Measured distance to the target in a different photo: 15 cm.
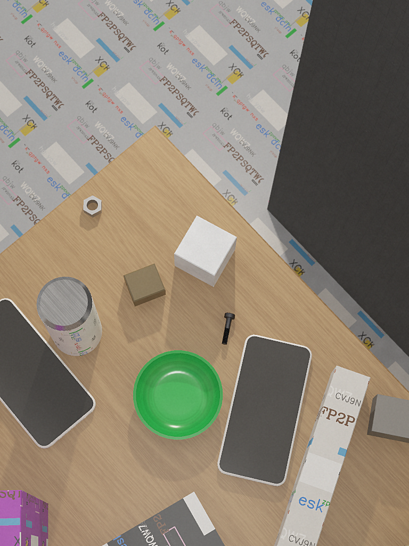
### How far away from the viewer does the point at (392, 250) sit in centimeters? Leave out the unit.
172.3

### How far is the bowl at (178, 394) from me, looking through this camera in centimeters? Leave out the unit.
116.4

